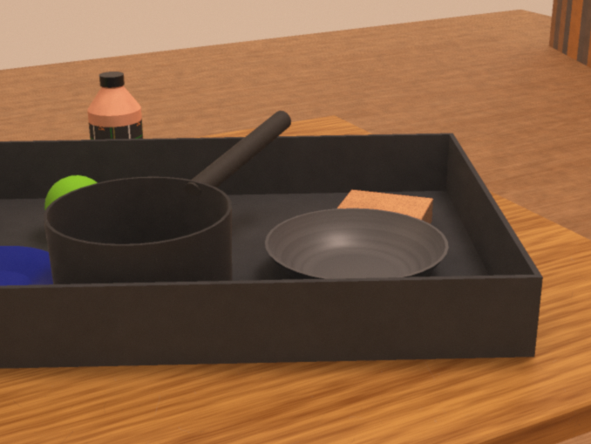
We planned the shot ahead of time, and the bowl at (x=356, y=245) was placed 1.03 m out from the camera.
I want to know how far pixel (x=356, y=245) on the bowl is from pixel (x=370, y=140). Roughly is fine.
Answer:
0.2 m.
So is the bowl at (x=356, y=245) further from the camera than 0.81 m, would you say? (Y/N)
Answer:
Y.
